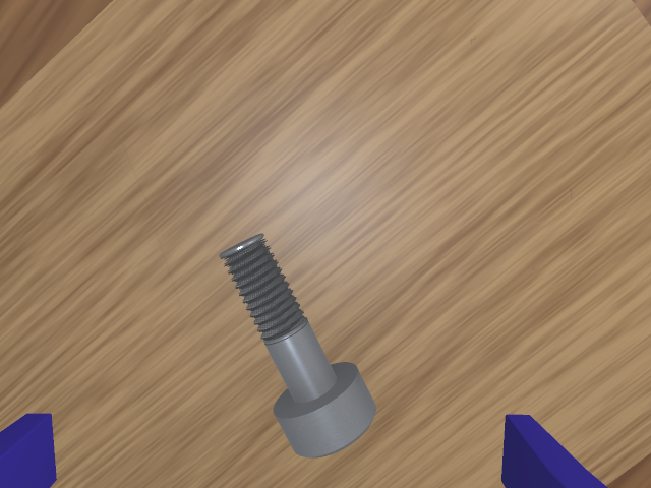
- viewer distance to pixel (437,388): 17.6 cm
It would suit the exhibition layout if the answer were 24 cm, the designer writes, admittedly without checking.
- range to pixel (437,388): 17.6 cm
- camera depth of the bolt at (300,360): 15.1 cm
